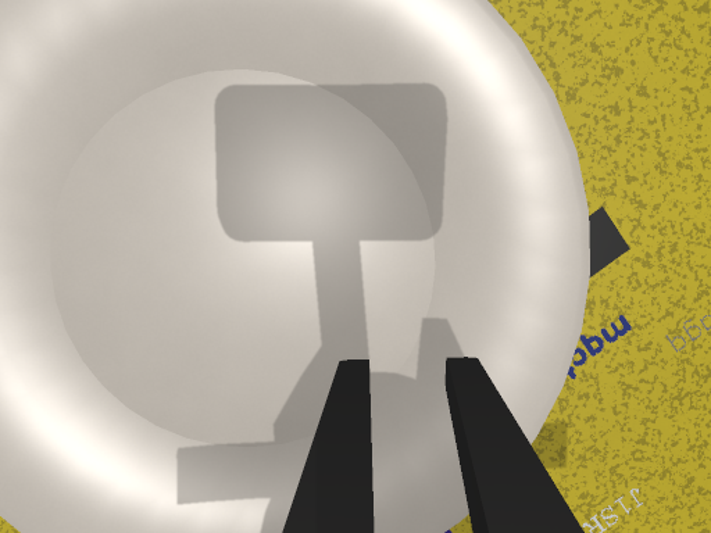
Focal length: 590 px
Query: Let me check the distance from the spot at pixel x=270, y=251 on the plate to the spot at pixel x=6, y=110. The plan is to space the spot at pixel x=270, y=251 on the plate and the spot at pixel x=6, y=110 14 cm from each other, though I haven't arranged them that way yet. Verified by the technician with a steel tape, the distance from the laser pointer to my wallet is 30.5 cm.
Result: The Euclidean distance from the spot at pixel x=270, y=251 on the plate to the spot at pixel x=6, y=110 measures 8.5 cm.
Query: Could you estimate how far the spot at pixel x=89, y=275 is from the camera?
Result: Seen from the camera, the spot at pixel x=89, y=275 lies at a depth of 18.3 cm.
